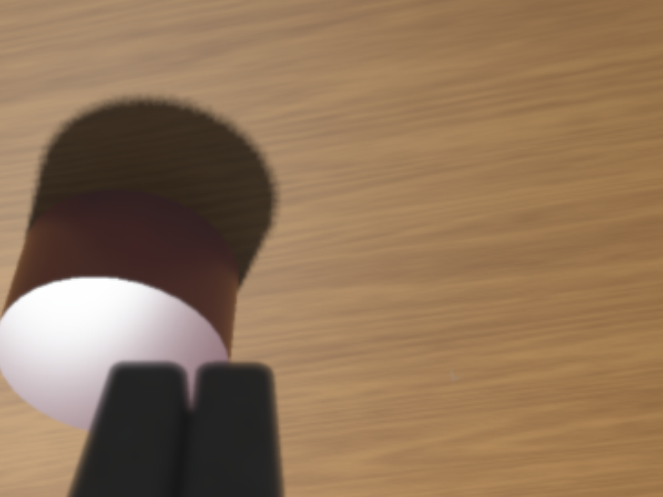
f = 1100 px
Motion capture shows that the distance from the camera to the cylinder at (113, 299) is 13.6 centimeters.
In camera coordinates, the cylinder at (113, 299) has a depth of 13.6 centimeters.
